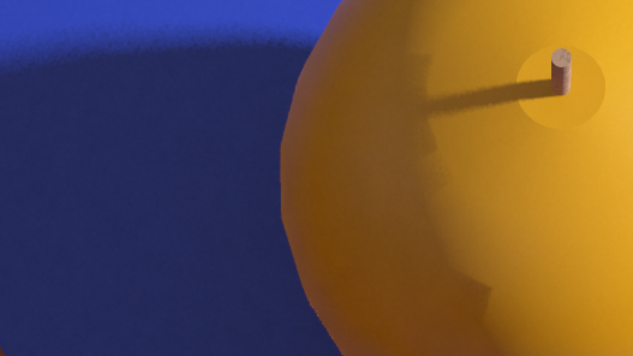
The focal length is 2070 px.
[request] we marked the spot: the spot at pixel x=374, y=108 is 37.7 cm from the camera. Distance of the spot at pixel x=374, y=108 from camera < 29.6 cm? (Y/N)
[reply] N.
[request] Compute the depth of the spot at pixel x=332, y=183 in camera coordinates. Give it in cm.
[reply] 38.3 cm.
